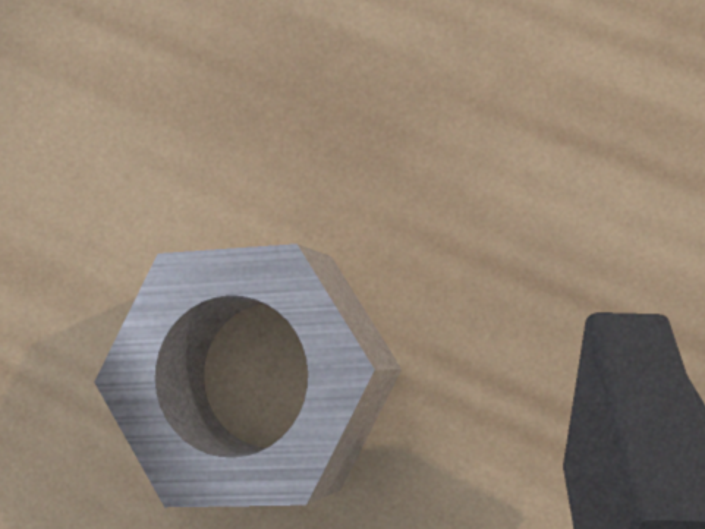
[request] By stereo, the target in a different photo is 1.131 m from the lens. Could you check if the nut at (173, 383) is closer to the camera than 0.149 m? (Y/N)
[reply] Y
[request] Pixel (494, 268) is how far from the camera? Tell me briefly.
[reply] Depth: 0.122 m.
